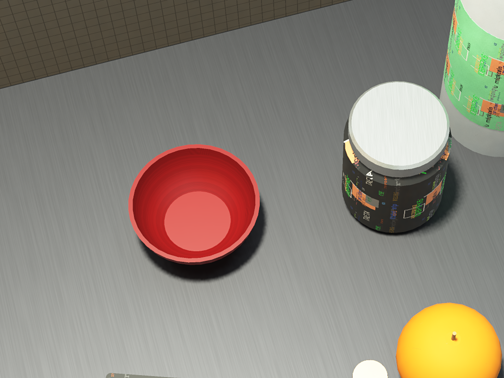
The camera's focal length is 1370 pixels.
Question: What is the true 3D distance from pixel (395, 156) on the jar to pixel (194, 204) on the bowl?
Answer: 17.2 centimeters.

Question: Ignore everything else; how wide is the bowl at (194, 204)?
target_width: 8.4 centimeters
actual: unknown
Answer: 9.2 centimeters.

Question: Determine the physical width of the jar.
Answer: 7.1 centimeters.

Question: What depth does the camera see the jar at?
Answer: 90.8 centimeters.

